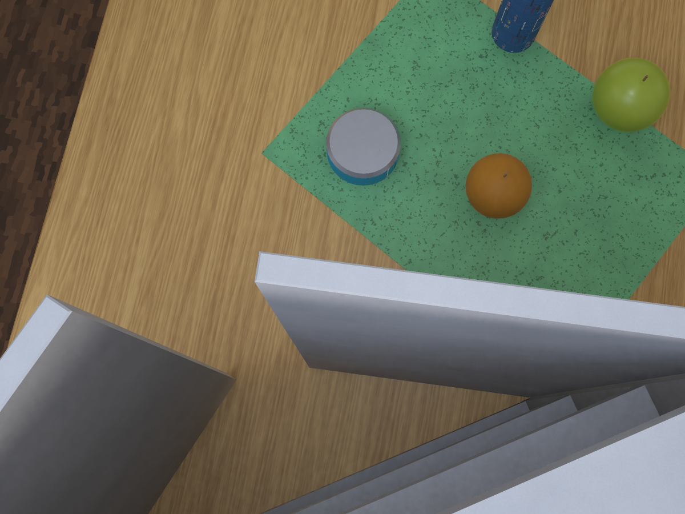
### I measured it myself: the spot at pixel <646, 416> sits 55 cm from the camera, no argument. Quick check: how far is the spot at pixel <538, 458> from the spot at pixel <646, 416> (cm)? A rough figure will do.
8

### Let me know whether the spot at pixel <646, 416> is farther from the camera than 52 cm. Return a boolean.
True

